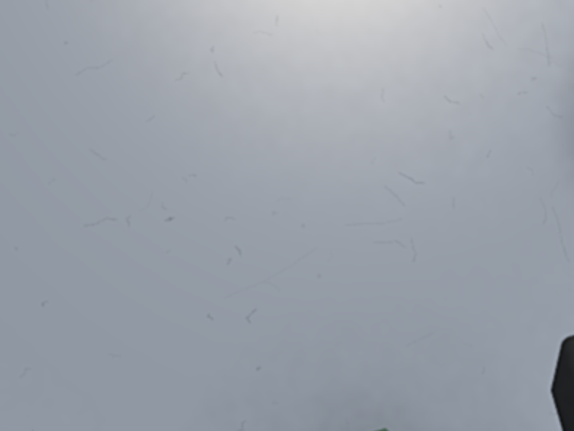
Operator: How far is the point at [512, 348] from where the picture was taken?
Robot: Approximately 0.372m.
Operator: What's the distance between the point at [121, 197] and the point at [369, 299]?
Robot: Estimated: 0.135m.
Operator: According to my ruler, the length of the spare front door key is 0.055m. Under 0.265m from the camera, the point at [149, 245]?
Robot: No
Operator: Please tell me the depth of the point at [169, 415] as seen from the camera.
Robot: I'd estimate 0.383m.
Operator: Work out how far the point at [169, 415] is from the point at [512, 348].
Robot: About 0.164m.
